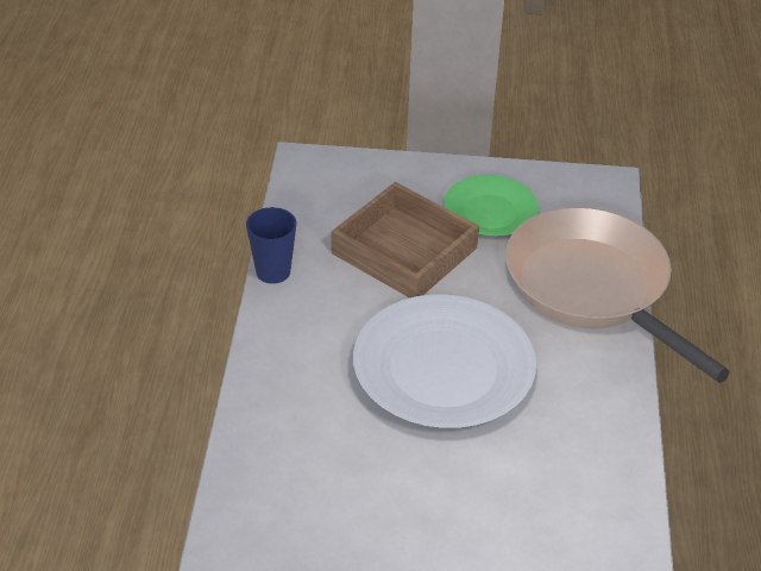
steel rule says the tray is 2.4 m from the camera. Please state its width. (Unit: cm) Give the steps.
Depth ≈ 240.0 cm (from the question)
Opposite edges: (356, 212), (454, 267)
Apparent size = √((454 - 356)² + (267 - 212)²) = 112 px
Focal length ≈ 1350 px
Physical size = depth × apparent size / focal length = 240.0 × 112 / 1350 = 19.9 cm
